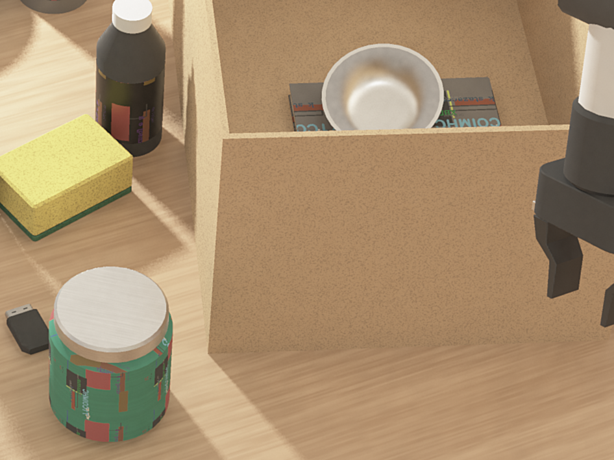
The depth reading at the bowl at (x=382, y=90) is 1.99 m.
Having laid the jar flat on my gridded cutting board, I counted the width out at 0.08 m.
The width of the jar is 0.08 m.
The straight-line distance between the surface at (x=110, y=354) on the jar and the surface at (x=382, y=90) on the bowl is 0.38 m.
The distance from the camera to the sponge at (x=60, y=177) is 1.79 m.
